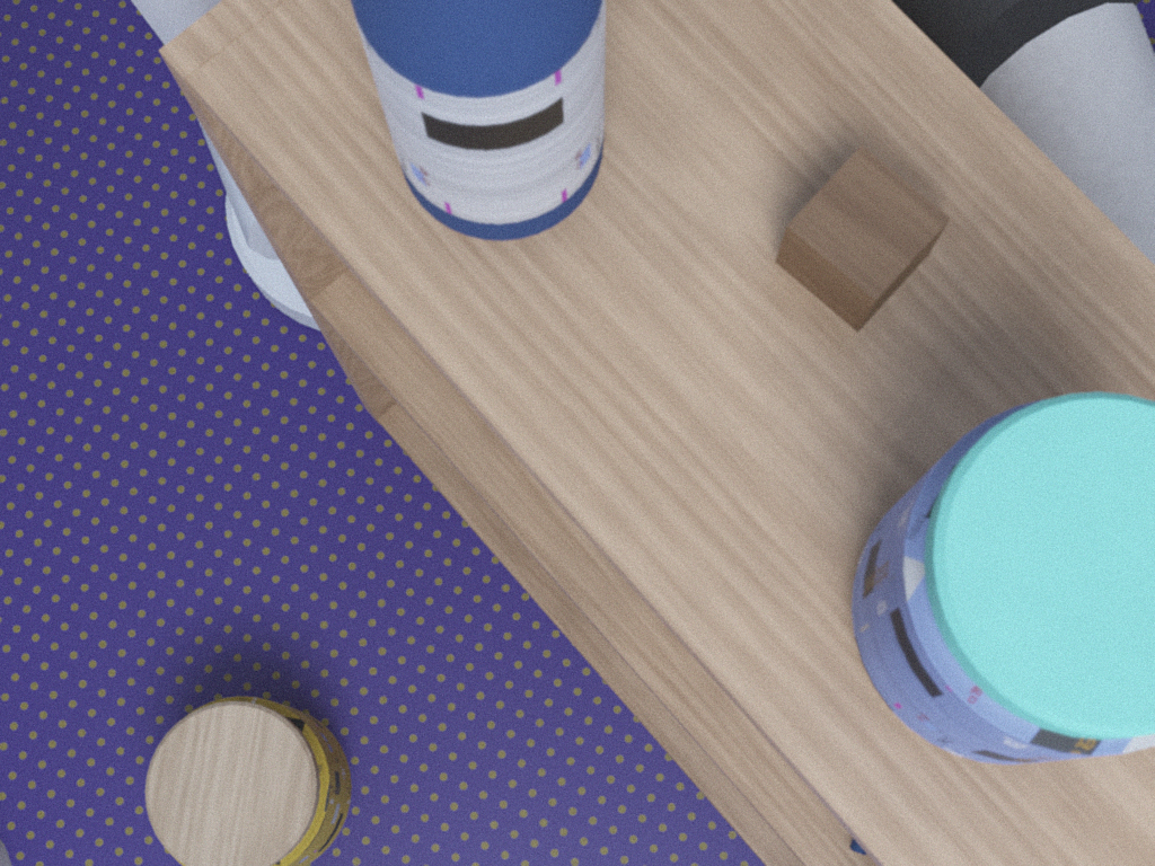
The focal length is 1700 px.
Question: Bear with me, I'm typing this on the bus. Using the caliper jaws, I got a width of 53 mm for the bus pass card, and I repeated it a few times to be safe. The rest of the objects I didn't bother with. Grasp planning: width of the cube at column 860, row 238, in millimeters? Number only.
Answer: 33

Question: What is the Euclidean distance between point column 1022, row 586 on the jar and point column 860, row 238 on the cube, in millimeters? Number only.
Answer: 128

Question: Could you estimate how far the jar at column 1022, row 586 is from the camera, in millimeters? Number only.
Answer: 359

